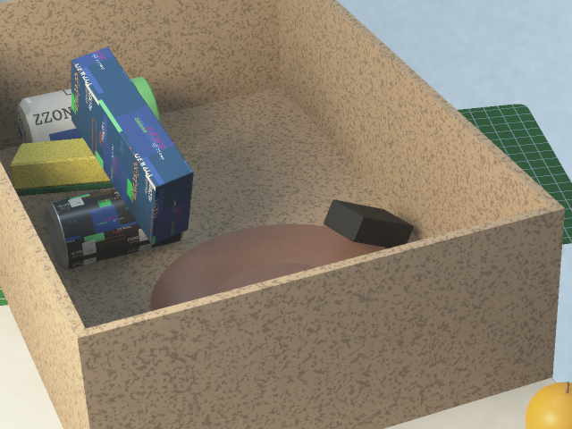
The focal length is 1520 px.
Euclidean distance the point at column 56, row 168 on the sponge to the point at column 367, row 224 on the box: 30.7 cm
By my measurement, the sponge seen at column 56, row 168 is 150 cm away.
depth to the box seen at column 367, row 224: 144.4 cm
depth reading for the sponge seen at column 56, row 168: 150 cm
